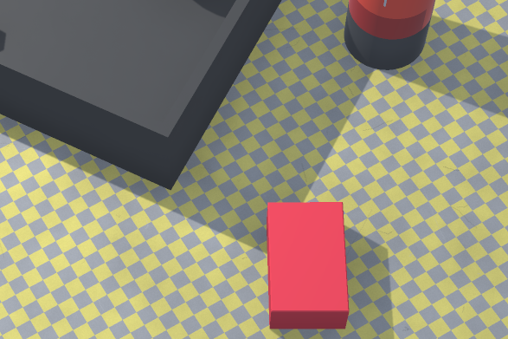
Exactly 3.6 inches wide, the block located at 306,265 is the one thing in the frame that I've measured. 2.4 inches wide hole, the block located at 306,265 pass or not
Nope.
